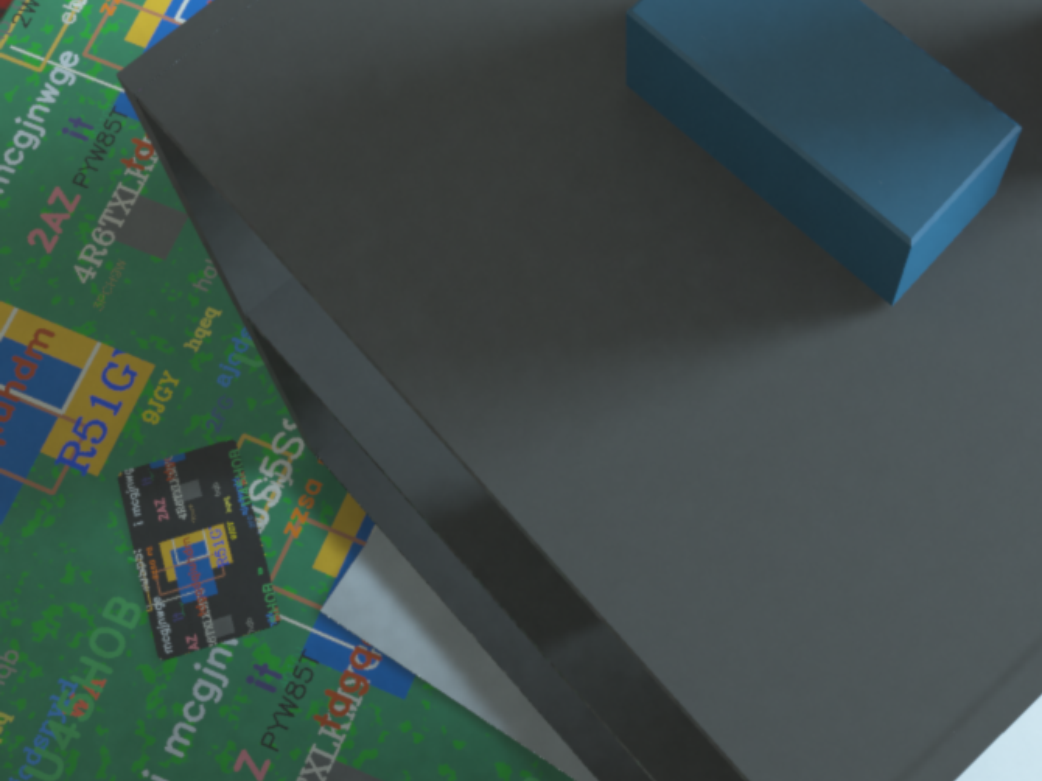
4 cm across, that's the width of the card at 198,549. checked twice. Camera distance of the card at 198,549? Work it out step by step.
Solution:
Actual size ≈ 4.0 cm (your figure)
Edges: (138, 564), (258, 534)
Size in the image = √((258 - 138)² + (564 - 534)²) = 124 px
Focal length ≈ 2180 px
Depth = focal length × actual size / size in the image = 2180 × 4.0 / 124 = 70.3 cm
